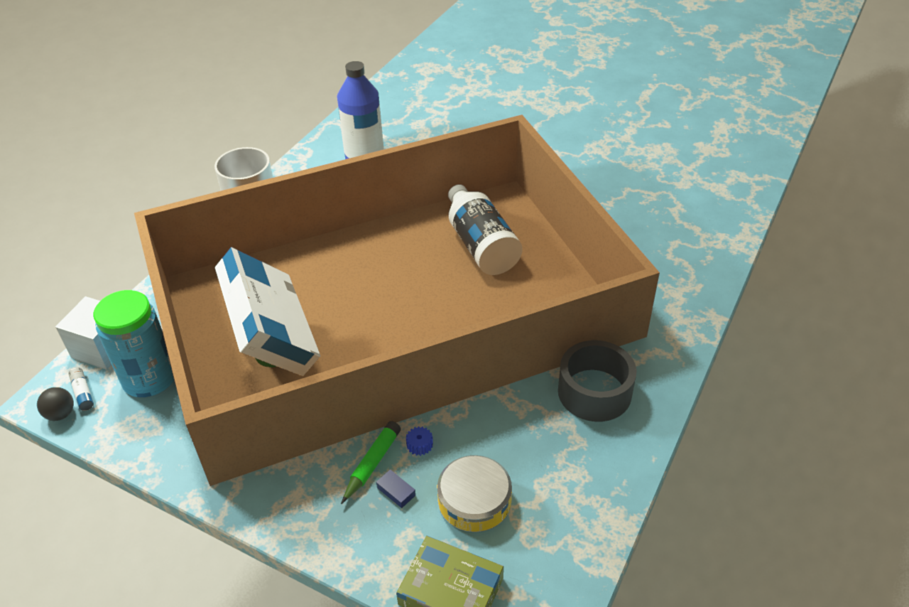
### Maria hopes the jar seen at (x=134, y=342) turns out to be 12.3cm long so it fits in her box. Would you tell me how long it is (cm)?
About 14.2cm.

